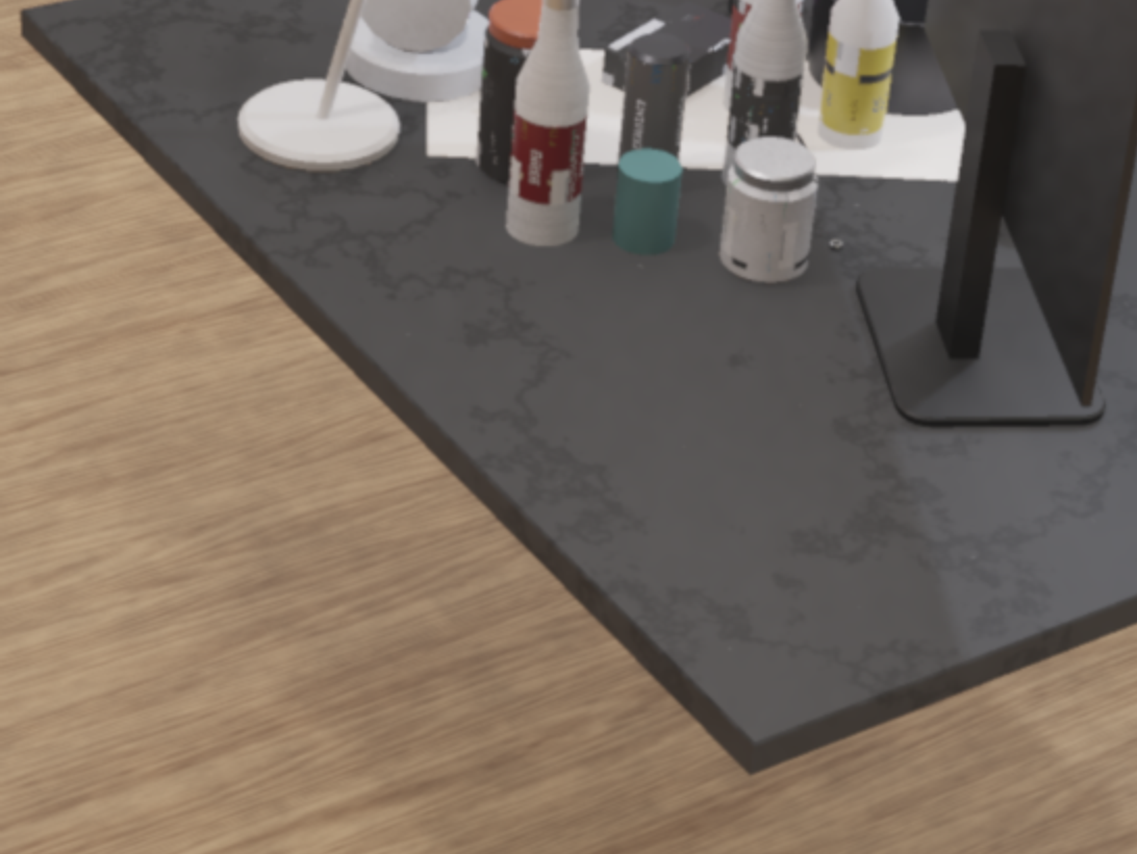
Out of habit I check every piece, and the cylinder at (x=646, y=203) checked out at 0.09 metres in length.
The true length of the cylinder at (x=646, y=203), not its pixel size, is 0.09 metres.
